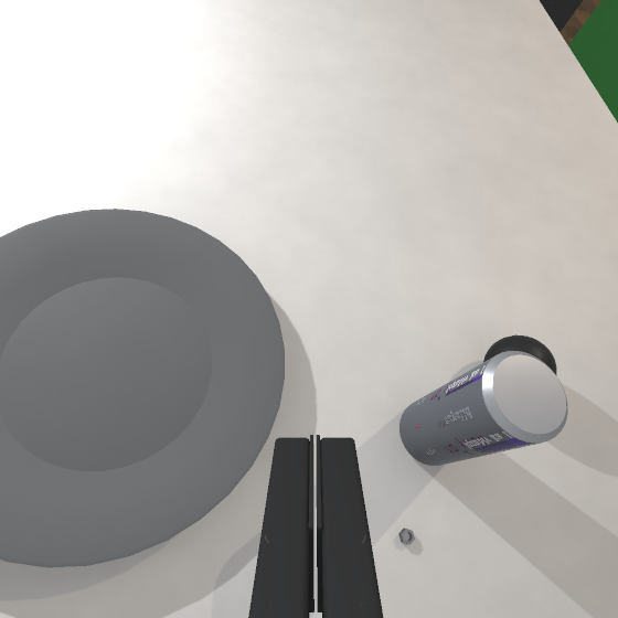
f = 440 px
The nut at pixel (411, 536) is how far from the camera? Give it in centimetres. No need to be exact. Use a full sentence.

The nut at pixel (411, 536) has a depth from the camera of 33 cm.

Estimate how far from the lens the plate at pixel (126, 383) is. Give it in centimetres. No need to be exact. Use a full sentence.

The plate at pixel (126, 383) sits 33 cm from the camera.

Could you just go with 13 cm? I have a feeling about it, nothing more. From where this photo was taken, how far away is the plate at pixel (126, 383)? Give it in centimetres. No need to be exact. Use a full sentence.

The scene depth at the plate at pixel (126, 383) is 33 cm.

